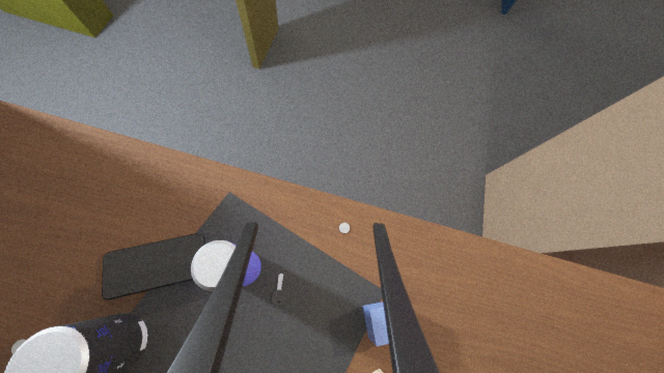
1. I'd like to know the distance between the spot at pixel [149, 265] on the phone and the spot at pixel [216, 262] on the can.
About 19 cm
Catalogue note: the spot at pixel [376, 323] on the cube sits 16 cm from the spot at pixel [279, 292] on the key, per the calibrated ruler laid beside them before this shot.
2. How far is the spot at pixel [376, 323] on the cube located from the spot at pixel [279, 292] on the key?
16 cm
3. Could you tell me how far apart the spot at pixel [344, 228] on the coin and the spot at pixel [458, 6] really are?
About 229 cm
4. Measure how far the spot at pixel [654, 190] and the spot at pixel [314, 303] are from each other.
About 96 cm
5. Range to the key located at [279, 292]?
About 42 cm
